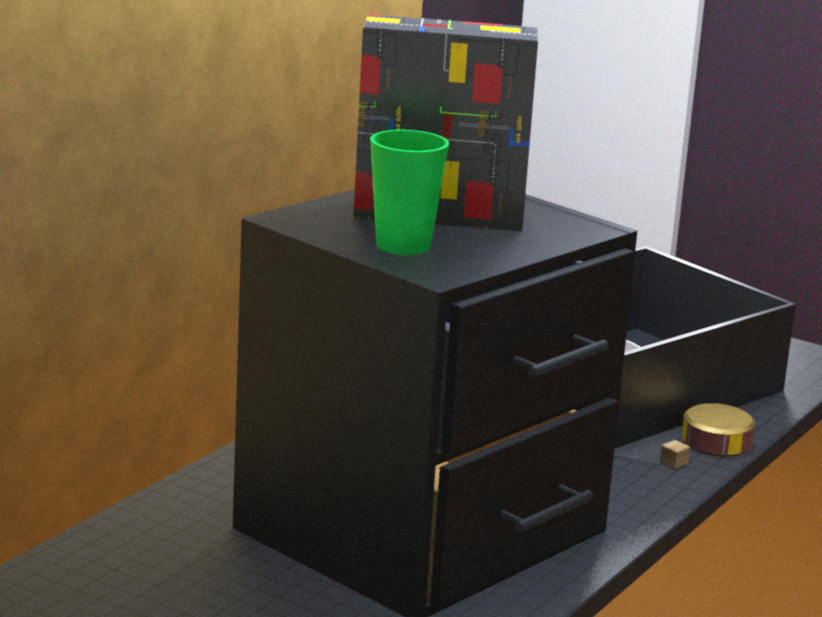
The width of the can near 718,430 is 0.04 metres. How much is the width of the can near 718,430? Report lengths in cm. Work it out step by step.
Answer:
Physical span ≈ 4.0 cm (as stated)
There's nothing to calculate: the width is 4.0 cm.
